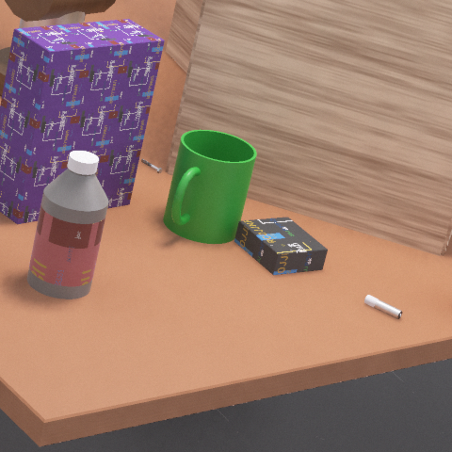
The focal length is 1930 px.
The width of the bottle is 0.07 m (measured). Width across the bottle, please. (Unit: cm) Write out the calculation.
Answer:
True span = 7.0 cm (your figure)
No estimate is needed, so the answer is 7.0 cm.
